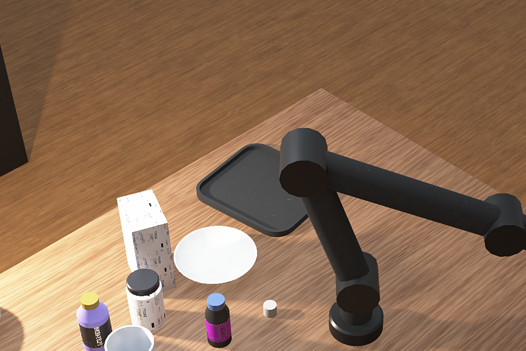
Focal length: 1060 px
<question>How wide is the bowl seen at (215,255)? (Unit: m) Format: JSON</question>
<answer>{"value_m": 0.15}</answer>
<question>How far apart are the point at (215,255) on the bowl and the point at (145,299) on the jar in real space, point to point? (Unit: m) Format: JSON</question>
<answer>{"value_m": 0.23}</answer>
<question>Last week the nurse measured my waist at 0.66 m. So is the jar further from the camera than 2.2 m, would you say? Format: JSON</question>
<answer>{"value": false}</answer>
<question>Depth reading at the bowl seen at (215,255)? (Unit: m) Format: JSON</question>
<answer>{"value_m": 2}</answer>
